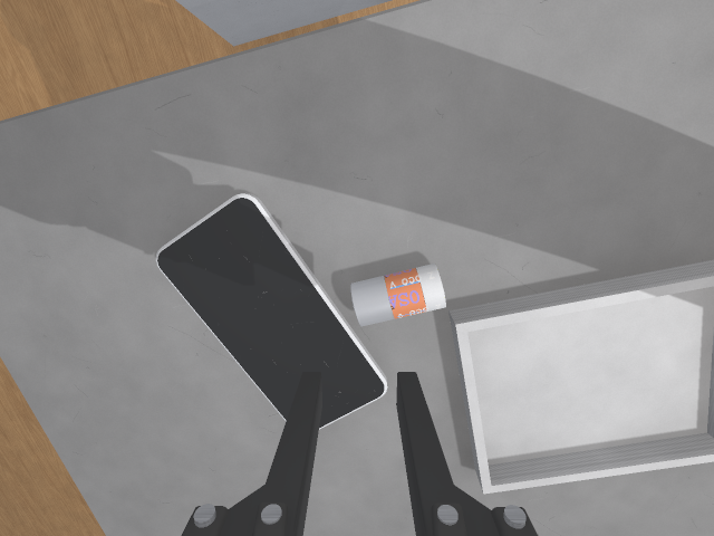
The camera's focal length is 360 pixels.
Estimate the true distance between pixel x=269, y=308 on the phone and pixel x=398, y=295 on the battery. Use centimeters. 8 centimeters.
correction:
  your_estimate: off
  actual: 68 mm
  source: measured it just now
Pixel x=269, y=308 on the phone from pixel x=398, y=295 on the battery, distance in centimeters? 6.8 centimeters.
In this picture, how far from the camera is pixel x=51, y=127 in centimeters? 17.1 centimeters.
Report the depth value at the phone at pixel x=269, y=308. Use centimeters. 18.7 centimeters.
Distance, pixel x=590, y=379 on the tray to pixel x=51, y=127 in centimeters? 30 centimeters.
